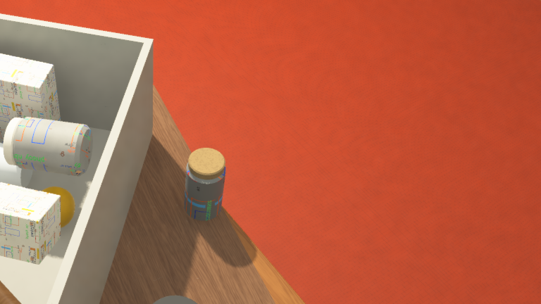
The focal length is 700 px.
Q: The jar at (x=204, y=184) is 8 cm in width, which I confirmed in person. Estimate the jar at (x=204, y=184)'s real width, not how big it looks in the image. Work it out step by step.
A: Physical span ≈ 8.0 cm (from the question)
No estimate is needed, so the answer is 8.0 cm.
